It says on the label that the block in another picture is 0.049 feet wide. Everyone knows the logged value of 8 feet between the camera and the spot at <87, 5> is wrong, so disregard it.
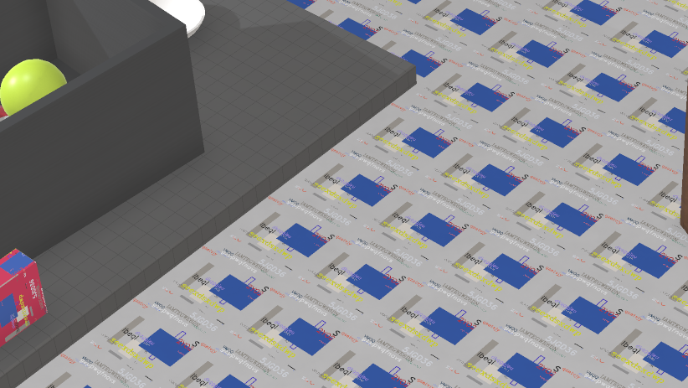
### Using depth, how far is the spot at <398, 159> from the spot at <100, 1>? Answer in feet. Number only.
4.3

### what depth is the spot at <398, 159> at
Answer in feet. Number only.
11.1

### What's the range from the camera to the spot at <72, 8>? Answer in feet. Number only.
7.2

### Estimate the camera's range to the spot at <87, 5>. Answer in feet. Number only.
7.1

